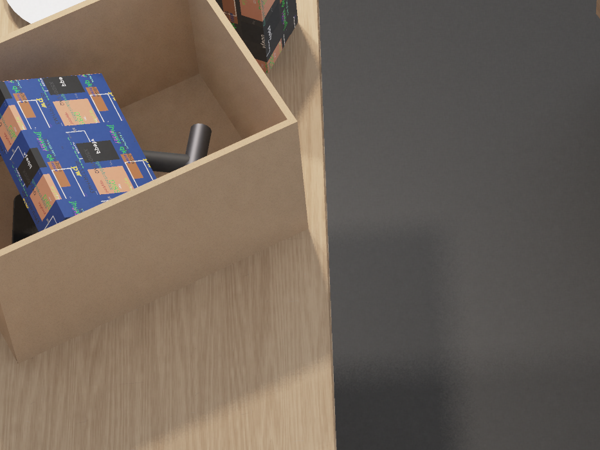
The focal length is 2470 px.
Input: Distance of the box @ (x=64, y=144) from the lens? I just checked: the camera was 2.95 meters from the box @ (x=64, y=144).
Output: 2.95 meters
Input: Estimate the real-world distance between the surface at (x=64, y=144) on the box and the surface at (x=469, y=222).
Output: 1.36 meters
